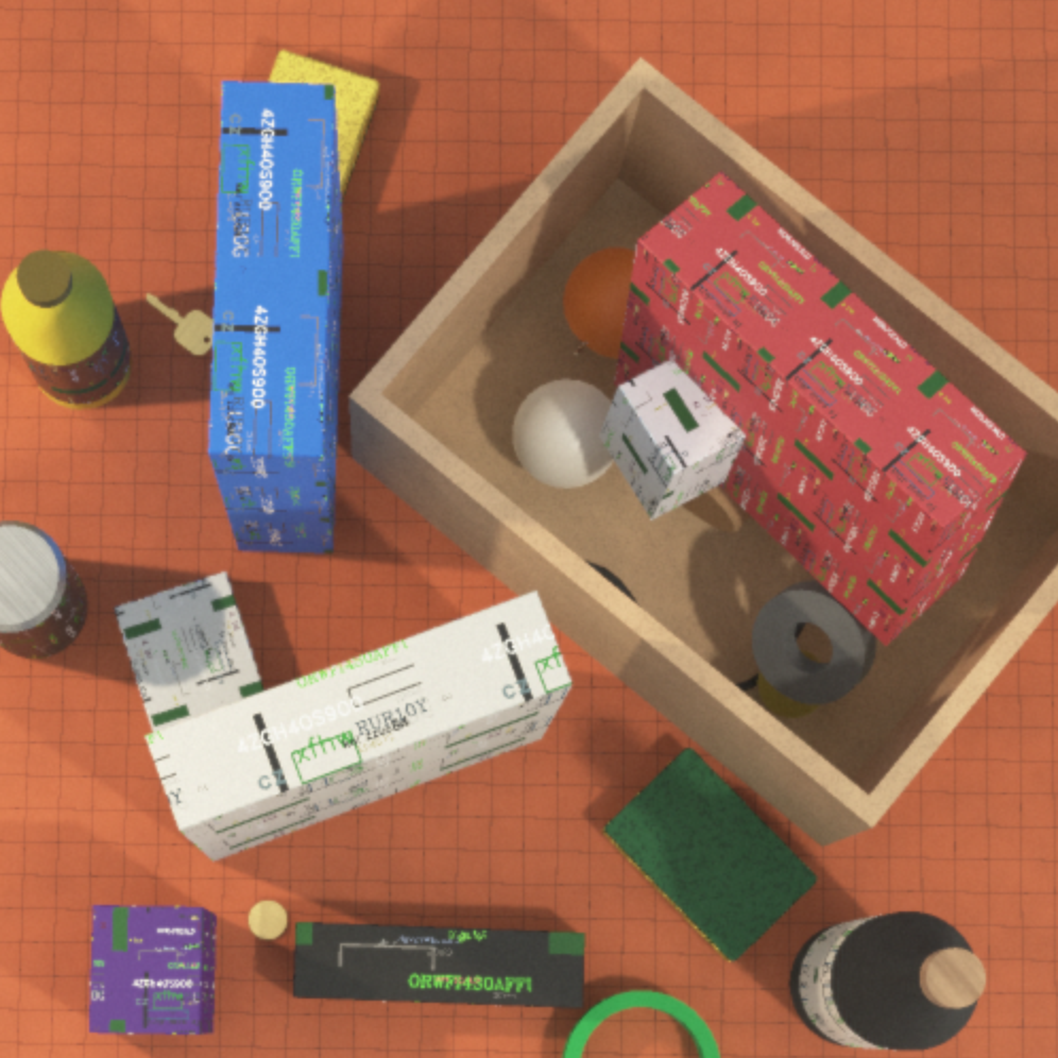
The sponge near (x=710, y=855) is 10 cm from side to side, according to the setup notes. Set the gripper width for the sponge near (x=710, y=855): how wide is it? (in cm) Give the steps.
Real size ~ 10.0 cm (as stated)
Answer: 10.0 cm
